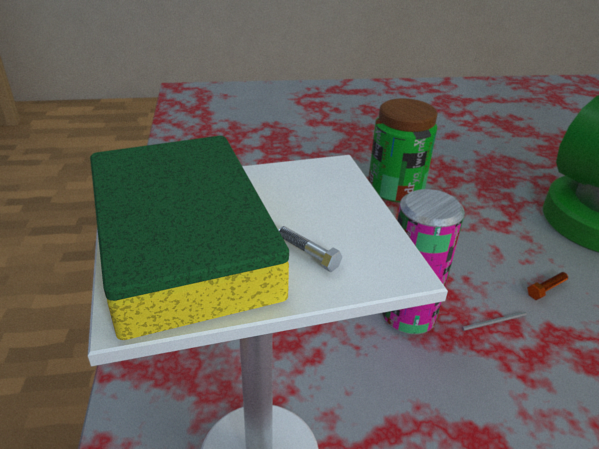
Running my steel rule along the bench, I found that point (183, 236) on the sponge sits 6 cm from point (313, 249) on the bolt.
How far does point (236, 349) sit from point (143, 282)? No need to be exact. about 30 cm
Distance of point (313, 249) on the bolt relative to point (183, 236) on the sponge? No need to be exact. 6 cm
